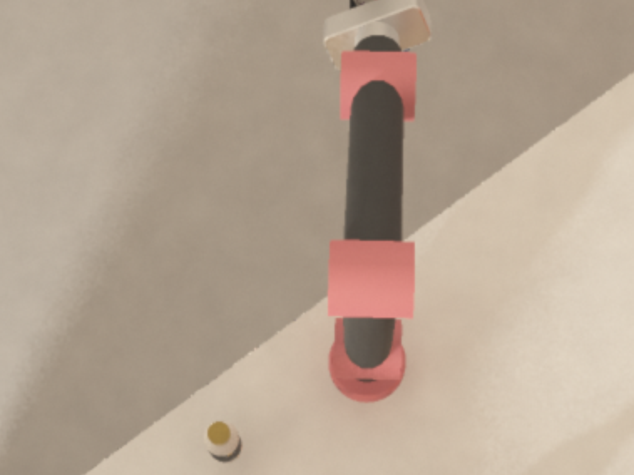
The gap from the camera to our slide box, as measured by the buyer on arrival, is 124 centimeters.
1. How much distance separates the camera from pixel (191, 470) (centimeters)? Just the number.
210
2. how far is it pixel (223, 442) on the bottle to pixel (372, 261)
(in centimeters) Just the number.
52
